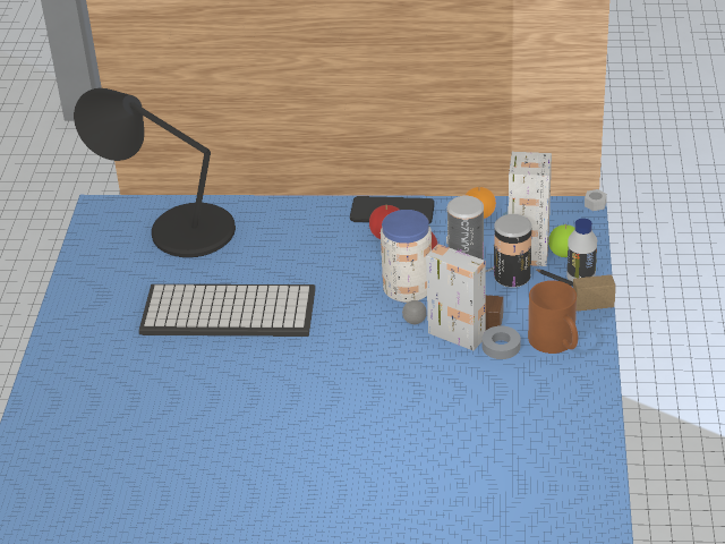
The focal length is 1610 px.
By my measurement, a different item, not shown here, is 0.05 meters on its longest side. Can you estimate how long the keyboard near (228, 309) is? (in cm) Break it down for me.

Depth ≈ 285.5 cm
Endpoints: (144, 309), (312, 310)
Size in the image = √((312 - 144)² + (310 - 309)²) = 168 px
True size = depth × size in the image / focal length = 285.5 × 168 / 1610 = 29.8 cm
